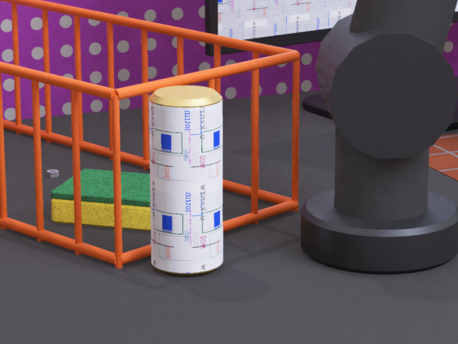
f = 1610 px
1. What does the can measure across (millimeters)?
52 mm
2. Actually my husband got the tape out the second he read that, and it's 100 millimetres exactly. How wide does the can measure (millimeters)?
100 mm
